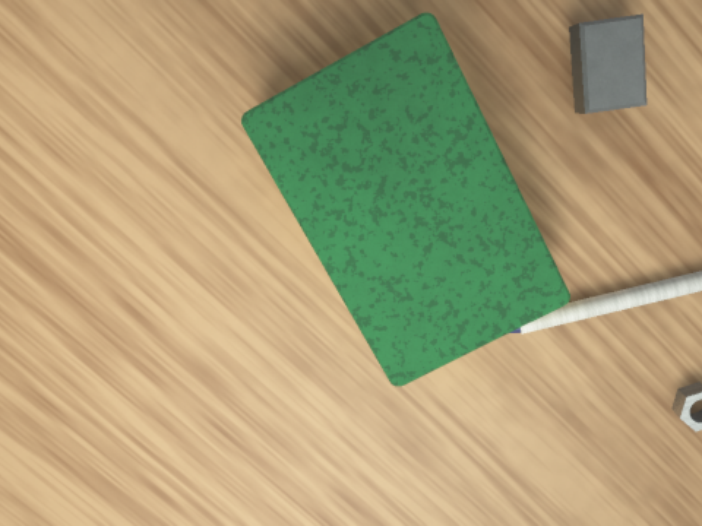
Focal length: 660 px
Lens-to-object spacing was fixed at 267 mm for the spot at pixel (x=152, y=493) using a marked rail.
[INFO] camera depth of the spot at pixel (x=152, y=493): 267 mm
